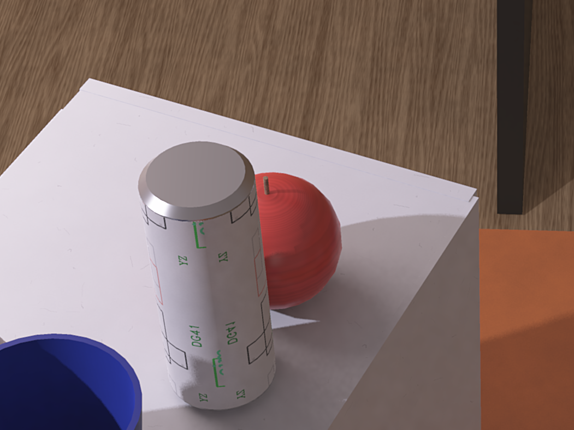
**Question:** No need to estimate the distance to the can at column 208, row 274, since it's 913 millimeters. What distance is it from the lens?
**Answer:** No need to estimate: it's 913 millimeters.

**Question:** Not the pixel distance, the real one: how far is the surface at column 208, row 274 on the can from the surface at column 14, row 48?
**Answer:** I get 2217 millimeters.

